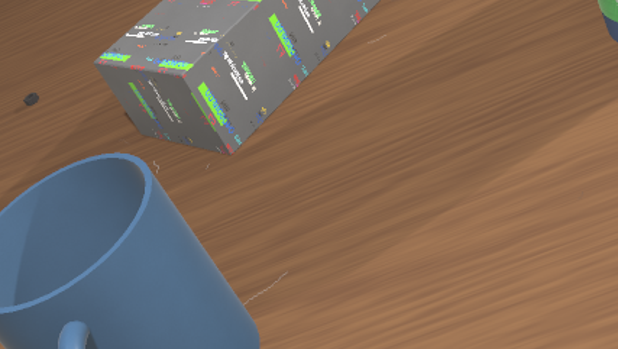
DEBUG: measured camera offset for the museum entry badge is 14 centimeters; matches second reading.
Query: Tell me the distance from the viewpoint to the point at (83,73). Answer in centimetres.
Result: Looks like 76.5 cm.
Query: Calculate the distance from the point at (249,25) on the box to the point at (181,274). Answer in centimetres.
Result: They're about 21.1 cm apart.
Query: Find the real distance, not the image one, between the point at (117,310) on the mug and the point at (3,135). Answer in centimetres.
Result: I get 39.6 cm.
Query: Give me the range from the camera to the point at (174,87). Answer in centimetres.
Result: Maybe 56.6 cm.
